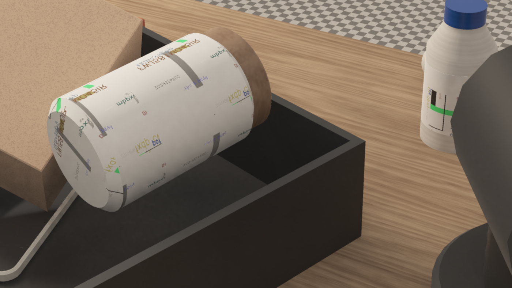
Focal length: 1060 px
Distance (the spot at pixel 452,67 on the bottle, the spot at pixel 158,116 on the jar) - 24.3 centimeters
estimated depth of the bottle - 75.5 centimeters
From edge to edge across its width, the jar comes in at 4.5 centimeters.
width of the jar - 4.5 centimeters
